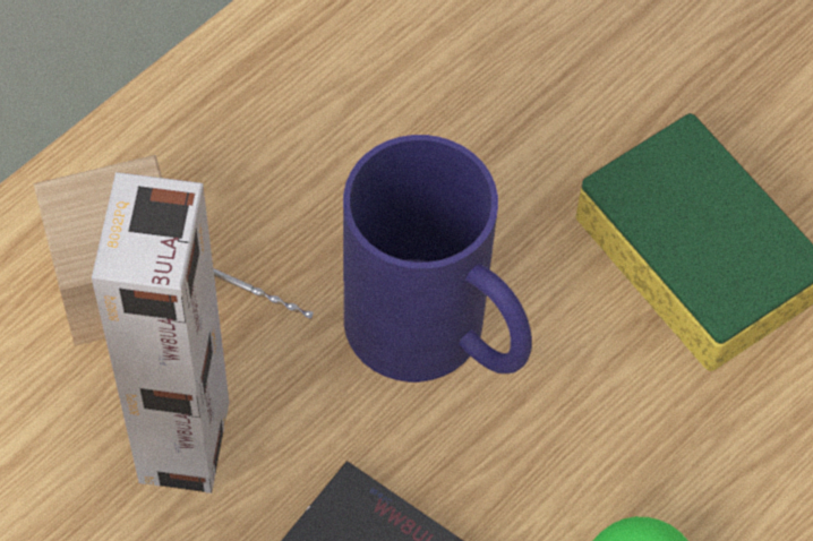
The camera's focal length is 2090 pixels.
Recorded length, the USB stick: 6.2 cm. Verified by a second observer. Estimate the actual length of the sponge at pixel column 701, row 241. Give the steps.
Distance from the camera ≈ 102.2 cm
Endpoints: (625, 151), (778, 328)
Apparent size = √((778 − 625)² + (328 − 151)²) = 234 px
Real size = distance from the camera × apparent size ÷ focal length = 102.2 × 234 ÷ 2090 = 11.4 cm
